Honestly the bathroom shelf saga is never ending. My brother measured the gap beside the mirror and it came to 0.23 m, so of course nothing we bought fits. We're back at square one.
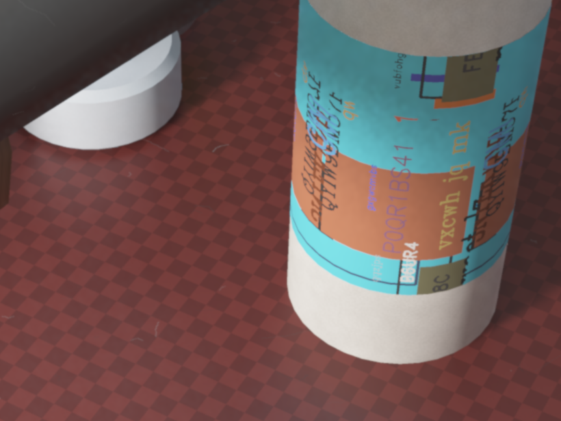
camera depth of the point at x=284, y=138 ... 0.72 m
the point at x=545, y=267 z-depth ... 0.67 m
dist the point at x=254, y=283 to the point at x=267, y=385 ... 0.06 m
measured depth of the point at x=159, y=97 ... 0.71 m
